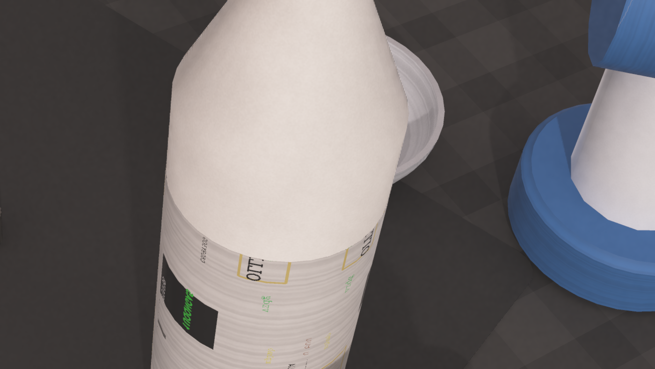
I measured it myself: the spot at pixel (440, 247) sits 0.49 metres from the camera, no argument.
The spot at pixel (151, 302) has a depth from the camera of 0.46 metres.
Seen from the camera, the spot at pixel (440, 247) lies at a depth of 0.49 metres.
